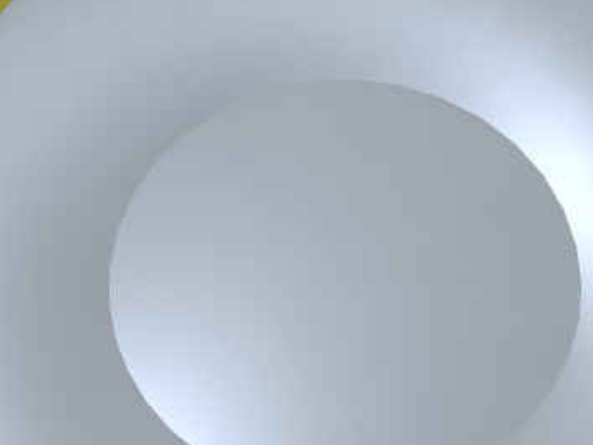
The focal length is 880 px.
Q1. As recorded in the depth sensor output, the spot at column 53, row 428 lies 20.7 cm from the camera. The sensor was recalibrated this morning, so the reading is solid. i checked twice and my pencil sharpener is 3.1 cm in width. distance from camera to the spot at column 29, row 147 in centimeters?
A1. Around 17.9 cm

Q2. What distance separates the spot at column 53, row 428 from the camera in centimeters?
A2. 20.7 cm

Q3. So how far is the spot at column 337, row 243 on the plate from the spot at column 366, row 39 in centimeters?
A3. Around 4.6 cm

